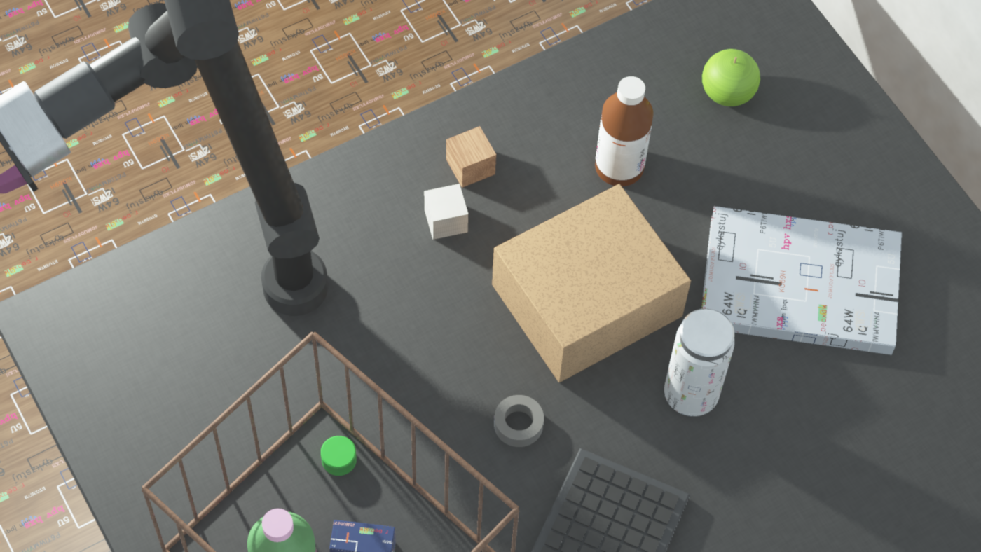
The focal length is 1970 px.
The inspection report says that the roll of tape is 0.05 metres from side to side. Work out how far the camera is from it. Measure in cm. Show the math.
Physical span = 5.0 cm (your figure)
Opposite edges: (494, 421), (543, 421)
Span in the image = 543 - 494 = 49 px
Depth = focal length * physical span / span in the image = 1970 * 5.0 / 49 = 201.0 cm
